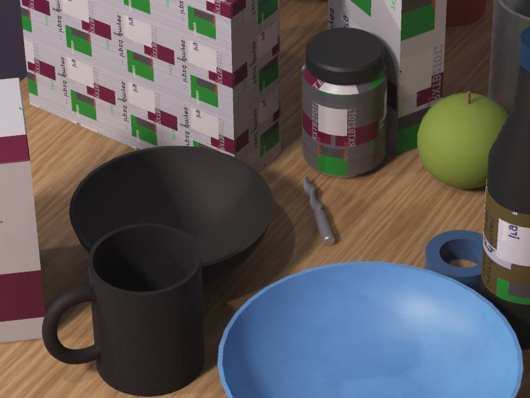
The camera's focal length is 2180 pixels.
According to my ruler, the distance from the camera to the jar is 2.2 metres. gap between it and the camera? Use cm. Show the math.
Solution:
Distance from the camera: about 220.0 cm, as given
Answer: 220.0 cm
